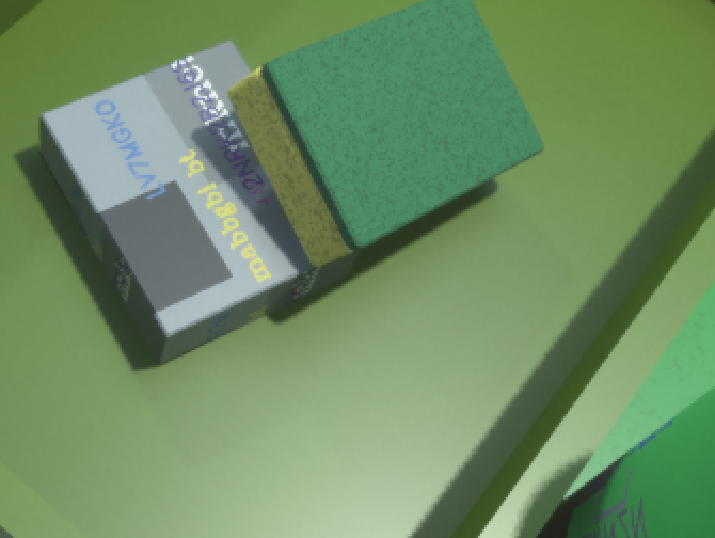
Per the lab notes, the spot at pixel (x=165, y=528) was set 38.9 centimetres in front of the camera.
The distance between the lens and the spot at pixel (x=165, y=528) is 38.9 centimetres.
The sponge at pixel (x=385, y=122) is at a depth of 40.2 centimetres.
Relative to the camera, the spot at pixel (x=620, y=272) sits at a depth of 46.1 centimetres.
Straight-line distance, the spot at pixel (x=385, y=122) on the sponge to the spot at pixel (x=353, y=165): 2 centimetres.
